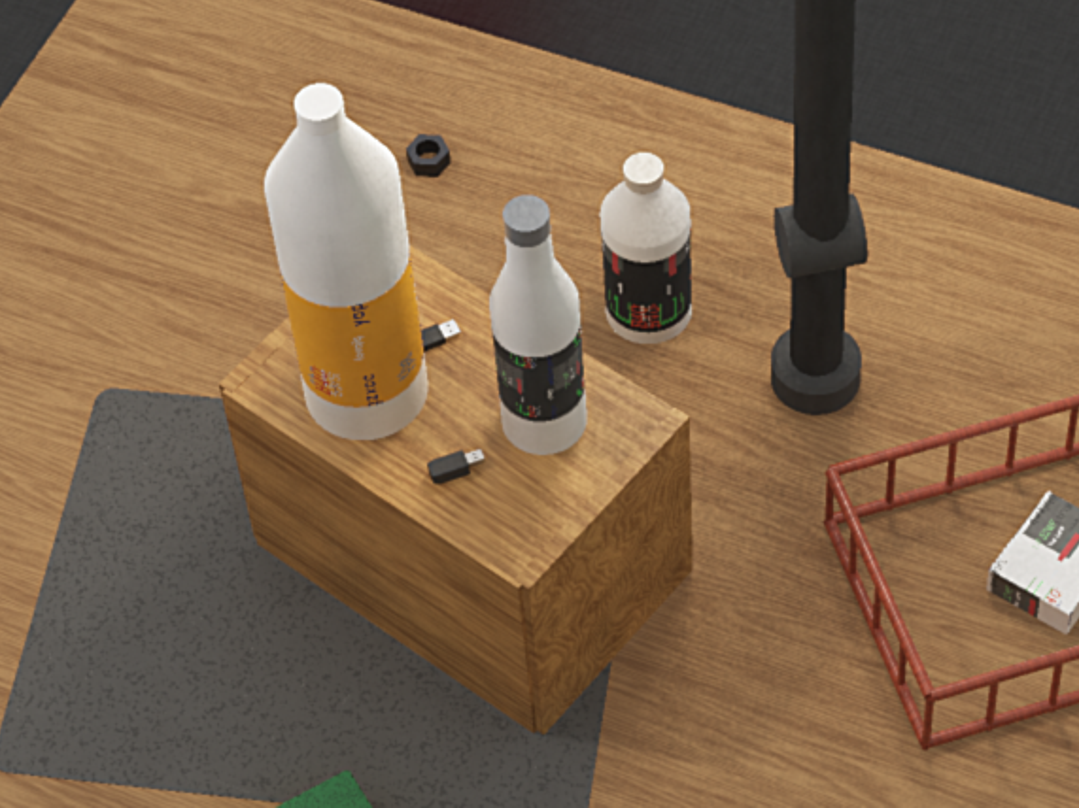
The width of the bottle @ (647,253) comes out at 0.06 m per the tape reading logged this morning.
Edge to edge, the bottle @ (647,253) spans 0.06 m.
